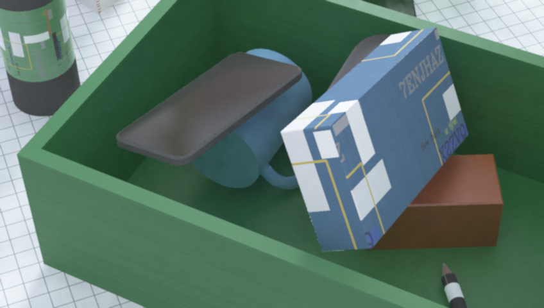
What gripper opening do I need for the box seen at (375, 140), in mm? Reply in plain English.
My estimate is 95 mm.
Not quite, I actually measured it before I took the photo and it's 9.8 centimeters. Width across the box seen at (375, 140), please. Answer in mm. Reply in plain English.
98 mm wide.
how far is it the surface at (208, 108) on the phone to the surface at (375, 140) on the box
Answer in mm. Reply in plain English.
I get 153 mm.
